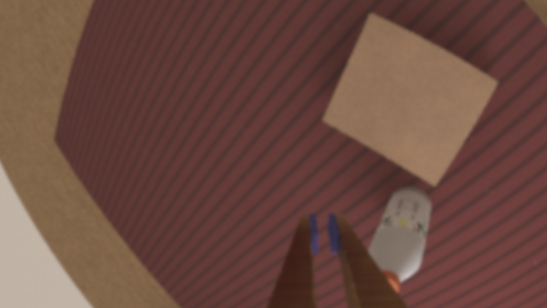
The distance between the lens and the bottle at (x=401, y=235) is 34.5 cm.
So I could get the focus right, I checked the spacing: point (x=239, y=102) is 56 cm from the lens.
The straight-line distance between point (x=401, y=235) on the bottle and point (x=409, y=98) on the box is 15.4 cm.
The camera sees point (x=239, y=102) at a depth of 56 cm.
